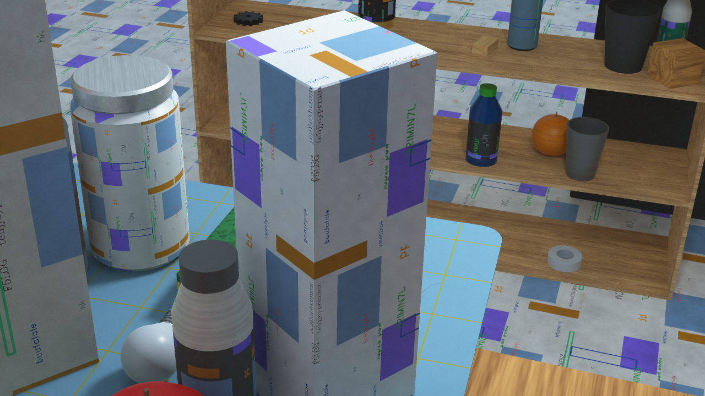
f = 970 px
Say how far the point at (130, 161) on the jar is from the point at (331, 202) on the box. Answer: approx. 213 millimeters
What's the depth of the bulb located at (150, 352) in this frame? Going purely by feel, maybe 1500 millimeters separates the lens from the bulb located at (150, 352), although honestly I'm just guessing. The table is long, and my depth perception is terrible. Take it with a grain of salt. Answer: approx. 552 millimeters
